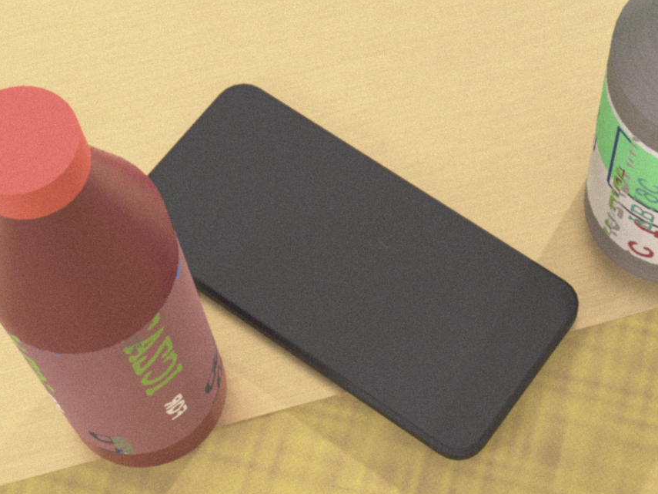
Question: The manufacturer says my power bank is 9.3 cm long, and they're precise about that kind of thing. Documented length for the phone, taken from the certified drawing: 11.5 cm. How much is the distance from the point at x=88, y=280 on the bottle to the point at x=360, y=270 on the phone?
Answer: about 11.3 cm

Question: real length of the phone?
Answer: 11.5 cm

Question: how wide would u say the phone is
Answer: about 5.6 cm

